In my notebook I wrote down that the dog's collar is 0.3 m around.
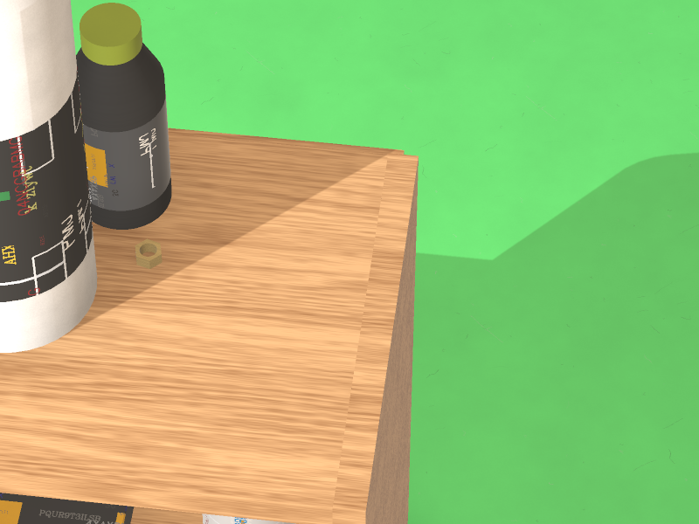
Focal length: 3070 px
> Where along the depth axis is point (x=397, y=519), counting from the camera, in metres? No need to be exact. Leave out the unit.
1.7
